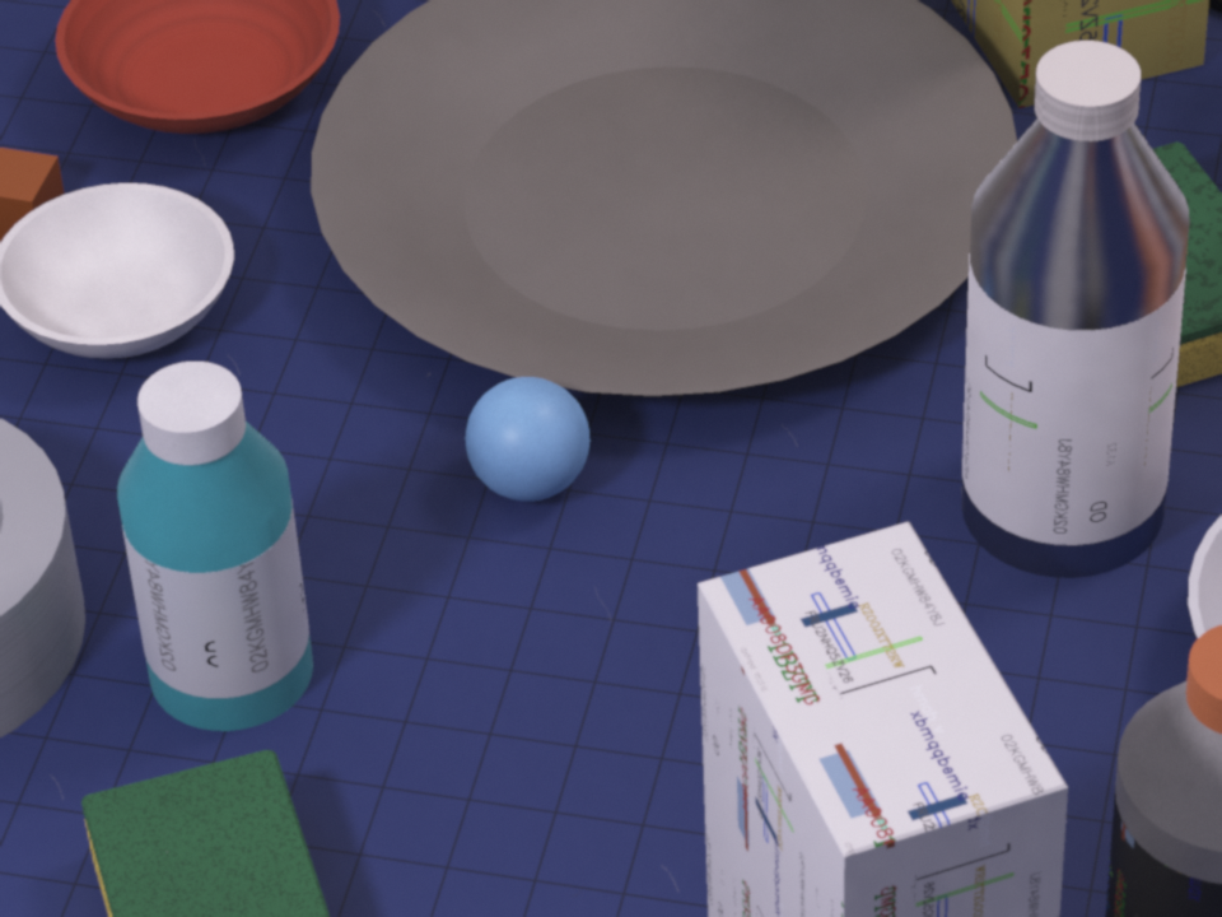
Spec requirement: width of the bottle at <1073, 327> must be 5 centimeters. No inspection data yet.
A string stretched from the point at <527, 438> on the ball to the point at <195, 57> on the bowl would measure 27 centimeters.
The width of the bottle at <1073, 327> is 6 centimeters.
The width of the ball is 4 centimeters.
